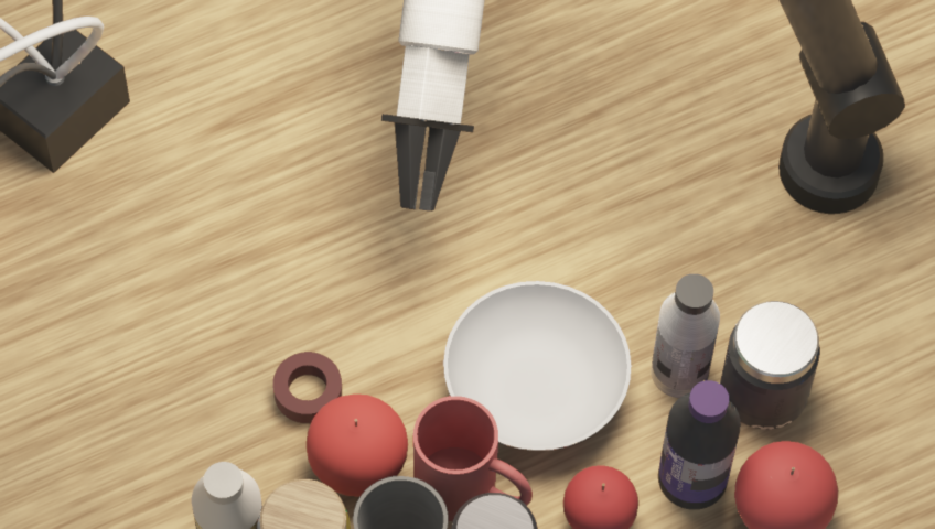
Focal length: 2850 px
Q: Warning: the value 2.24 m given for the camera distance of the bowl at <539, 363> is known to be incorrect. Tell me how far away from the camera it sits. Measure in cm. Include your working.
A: Actual size ≈ 14.7 cm
Opposite edges: (475, 302), (603, 424)
Apparent size = √((603 − 475)² + (424 − 302)²) = 177 px
Depth = focal length × actual size / apparent size = 2850 × 14.7 / 177 = 236.7 cm
